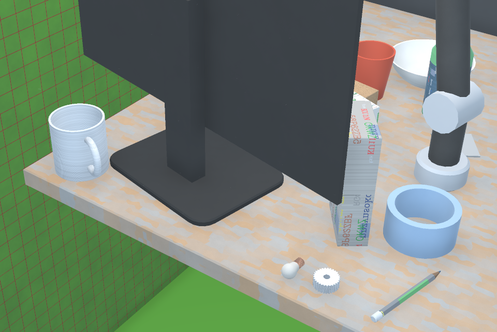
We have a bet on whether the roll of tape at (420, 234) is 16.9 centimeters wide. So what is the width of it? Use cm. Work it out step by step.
Distance from the camera ≈ 101.7 cm
Endpoints: (385, 214), (458, 228)
Span in the image = √((458 - 385)² + (228 - 214)²) = 74 px
Focal length ≈ 800 px
True span = distance from the camera · span in the image / focal length = 101.7 · 74 / 800 = 9.4 cm
